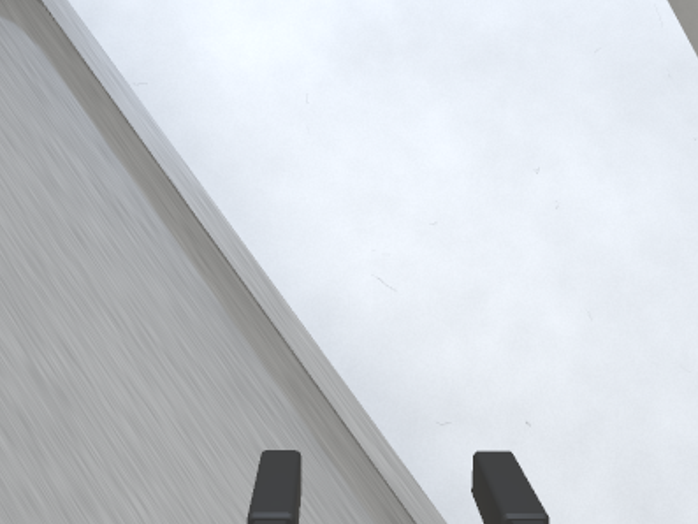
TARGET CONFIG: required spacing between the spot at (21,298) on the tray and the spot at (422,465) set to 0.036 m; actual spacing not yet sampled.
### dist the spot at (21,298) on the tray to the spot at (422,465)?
Roughly 0.142 m.

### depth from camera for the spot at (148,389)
Depth: 0.192 m.

